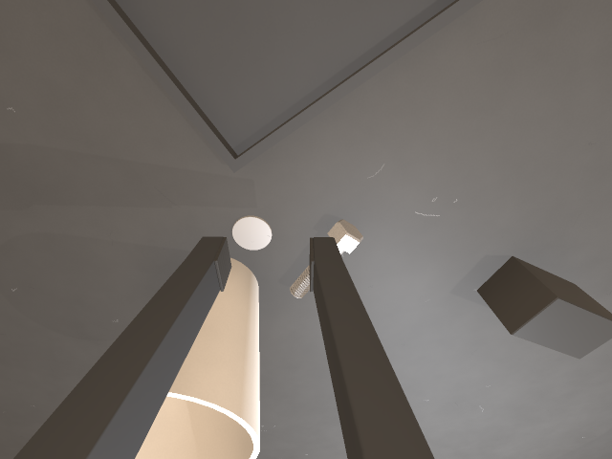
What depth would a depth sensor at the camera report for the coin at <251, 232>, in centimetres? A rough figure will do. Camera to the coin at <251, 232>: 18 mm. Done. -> Roughly 18 centimeters. The 18 mm figure must have the wrong number or unit.
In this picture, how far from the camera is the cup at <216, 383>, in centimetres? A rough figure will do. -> 11 centimeters
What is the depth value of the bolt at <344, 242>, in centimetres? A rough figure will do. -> 17 centimeters
